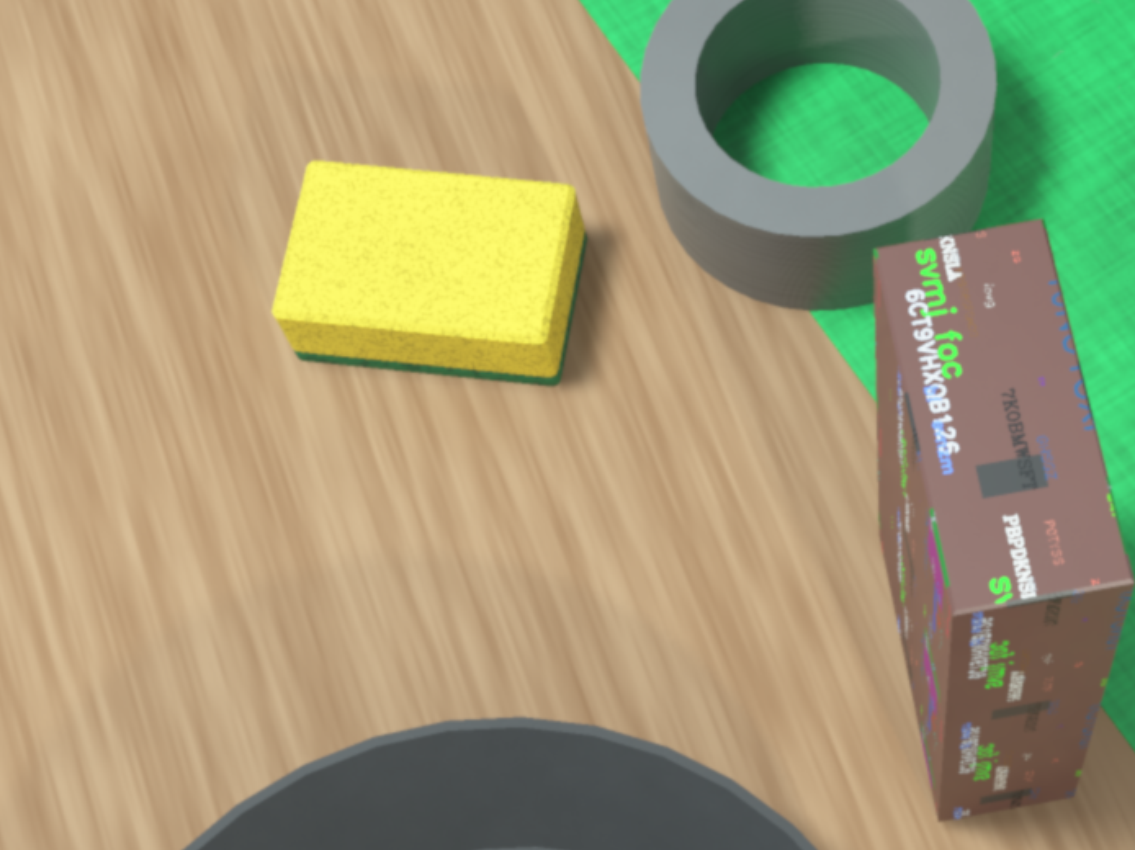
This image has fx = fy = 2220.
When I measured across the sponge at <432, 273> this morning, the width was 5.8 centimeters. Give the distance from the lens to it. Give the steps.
Physical span = 5.8 cm (given)
Opposite edges: (419, 371), (440, 173)
Span in the image = √((440 − 419)² + (371 − 173)²) = 199 px
Depth = focal length × physical span ÷ span in the image = 2220 × 5.8 ÷ 199 = 64.7 cm
